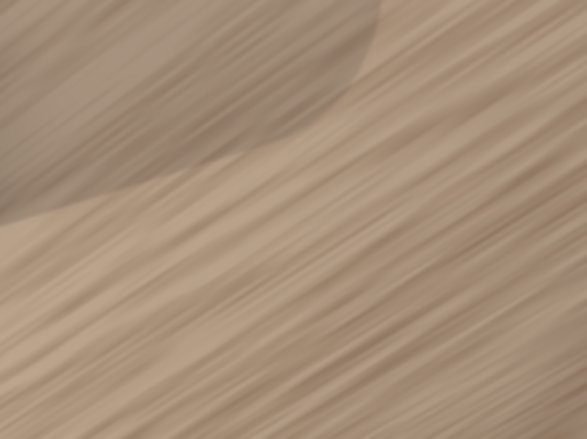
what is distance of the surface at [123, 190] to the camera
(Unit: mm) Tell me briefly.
That's 295 mm.
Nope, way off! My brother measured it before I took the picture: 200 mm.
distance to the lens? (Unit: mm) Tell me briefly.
The camera is 200 mm from the surface at [123, 190].
